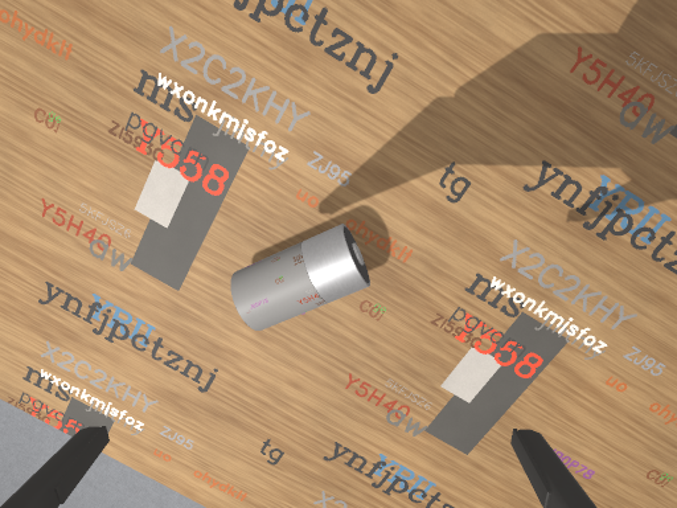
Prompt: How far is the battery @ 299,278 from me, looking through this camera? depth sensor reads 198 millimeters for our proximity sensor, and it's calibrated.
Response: Maybe 174 millimeters.

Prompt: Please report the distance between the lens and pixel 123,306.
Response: I'd say 223 millimeters.

